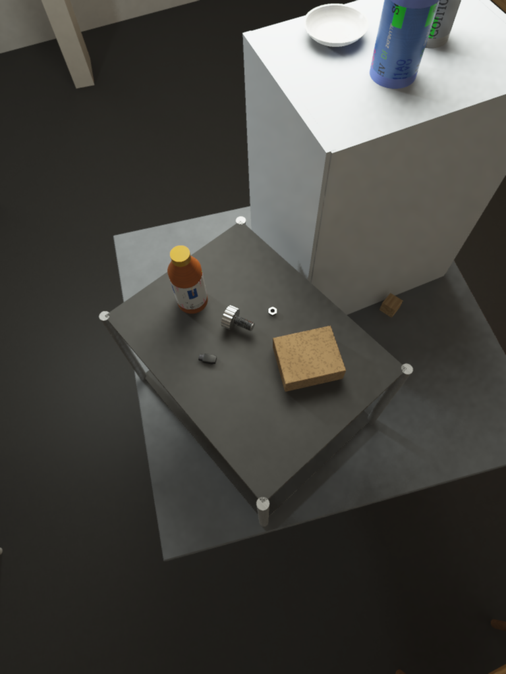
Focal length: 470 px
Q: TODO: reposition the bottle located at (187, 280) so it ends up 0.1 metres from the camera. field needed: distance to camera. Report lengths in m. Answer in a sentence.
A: The distance between the lens and the bottle located at (187, 280) is 0.726 m.
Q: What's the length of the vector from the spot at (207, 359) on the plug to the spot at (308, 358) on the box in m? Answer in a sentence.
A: The distance from the spot at (207, 359) on the plug to the spot at (308, 358) on the box is 0.164 m.
